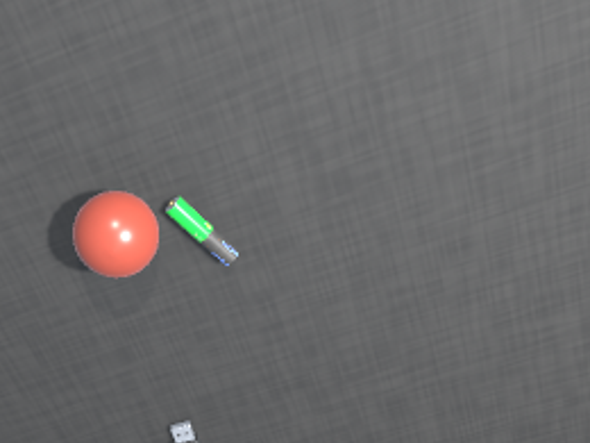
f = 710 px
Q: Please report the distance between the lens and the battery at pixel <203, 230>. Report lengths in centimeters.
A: approx. 36.7 centimetres
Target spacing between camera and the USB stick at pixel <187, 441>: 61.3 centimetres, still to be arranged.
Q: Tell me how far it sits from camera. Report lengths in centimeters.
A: approx. 42.4 centimetres
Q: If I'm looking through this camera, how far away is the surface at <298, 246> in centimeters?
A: approx. 39 centimetres
